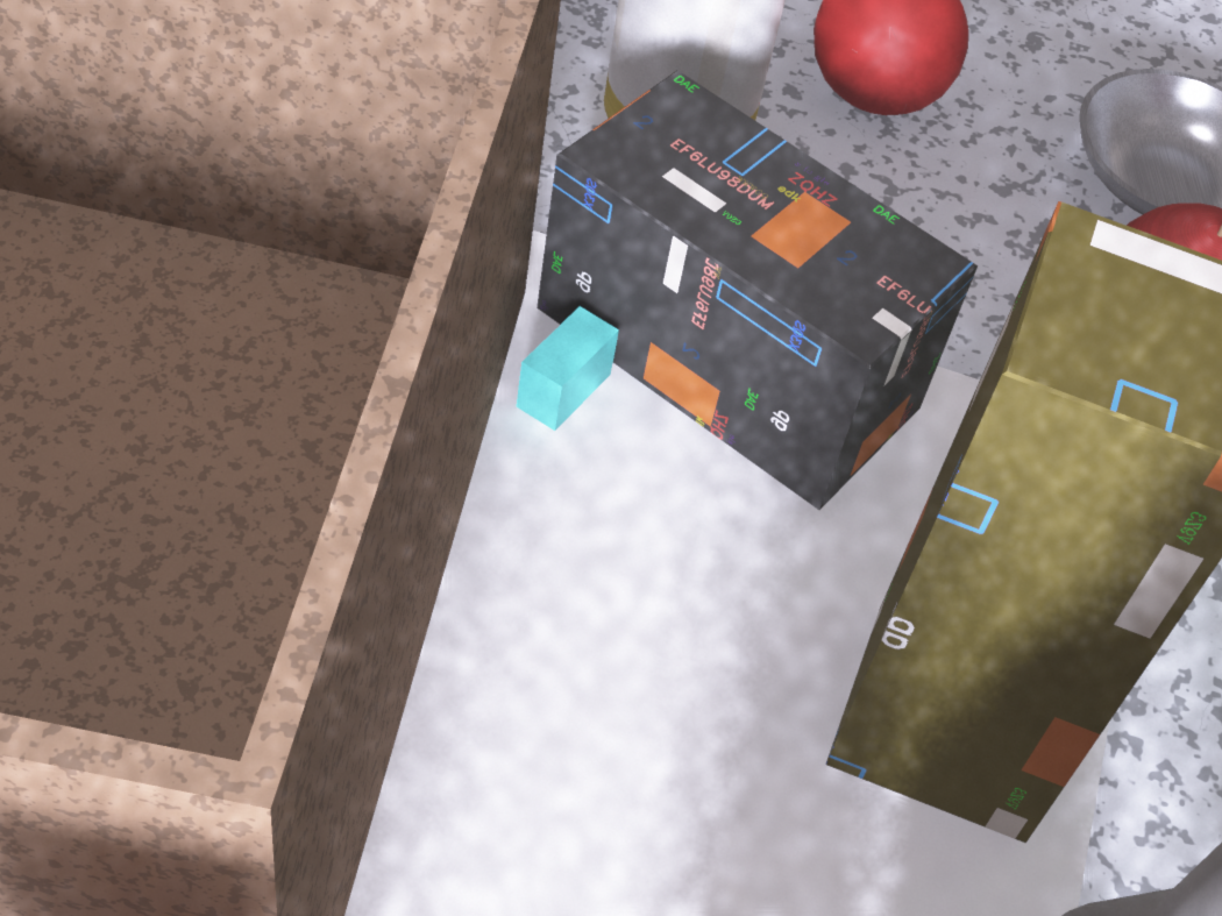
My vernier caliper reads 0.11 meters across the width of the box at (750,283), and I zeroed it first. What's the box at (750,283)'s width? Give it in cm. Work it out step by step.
Physical span ≈ 11.0 cm (your figure)
So the width is 11.0 cm.
